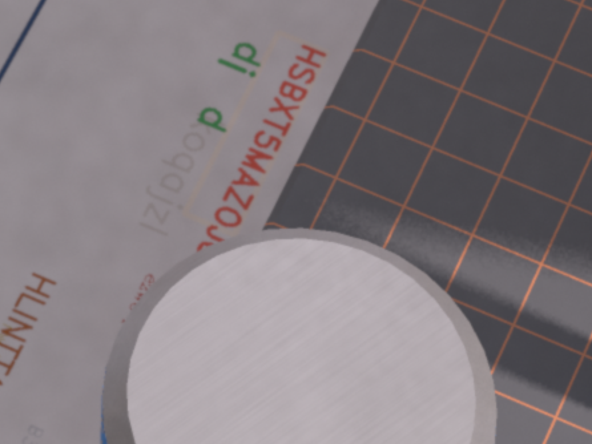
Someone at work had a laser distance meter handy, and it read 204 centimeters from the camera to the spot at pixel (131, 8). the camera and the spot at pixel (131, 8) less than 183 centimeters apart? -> No.
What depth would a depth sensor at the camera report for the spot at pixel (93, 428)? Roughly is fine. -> That's 190 centimeters.
